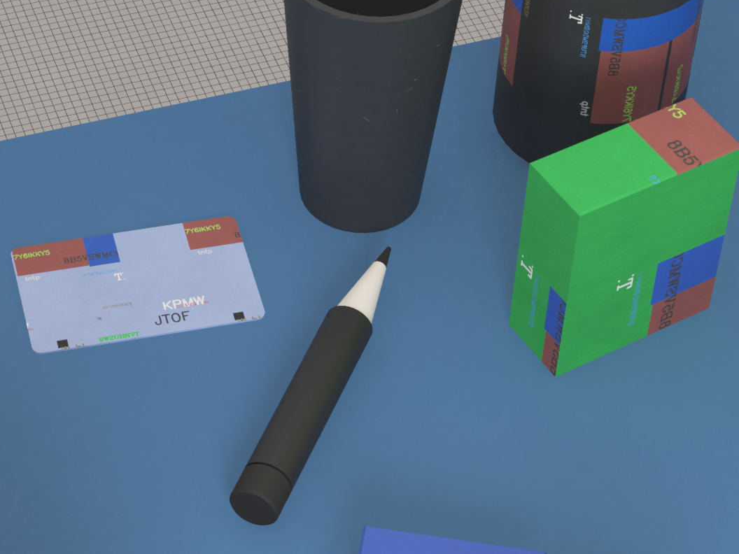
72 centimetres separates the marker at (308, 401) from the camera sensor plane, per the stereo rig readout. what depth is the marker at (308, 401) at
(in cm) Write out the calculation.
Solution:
Depth ≈ 72.0 cm, as given
Answer: 72.0 cm
